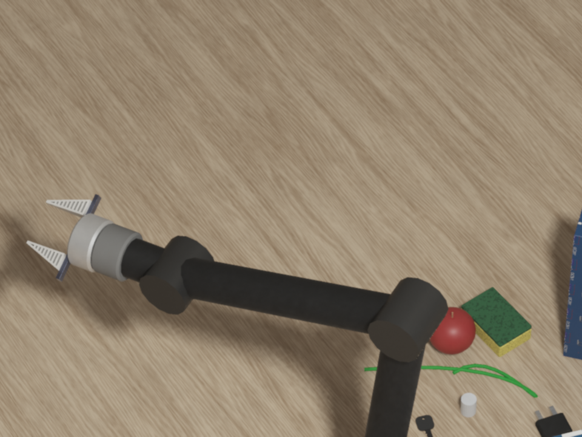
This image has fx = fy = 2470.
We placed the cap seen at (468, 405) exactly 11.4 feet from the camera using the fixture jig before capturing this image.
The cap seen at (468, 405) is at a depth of 11.4 feet.
